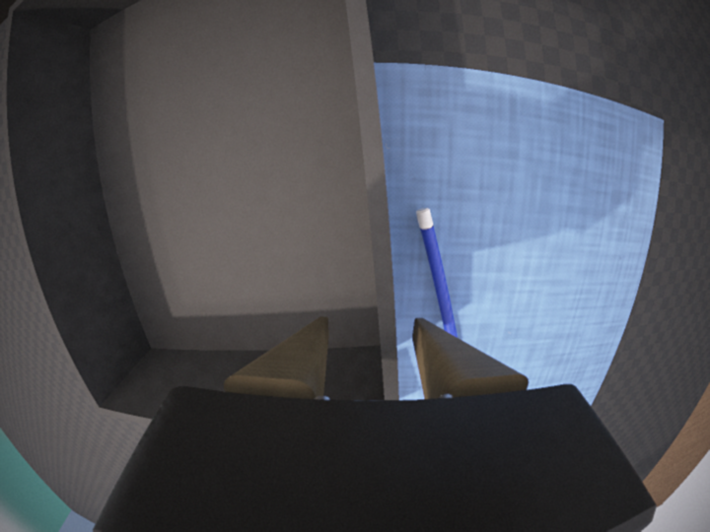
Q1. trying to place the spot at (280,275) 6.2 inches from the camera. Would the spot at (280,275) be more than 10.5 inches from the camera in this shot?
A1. no

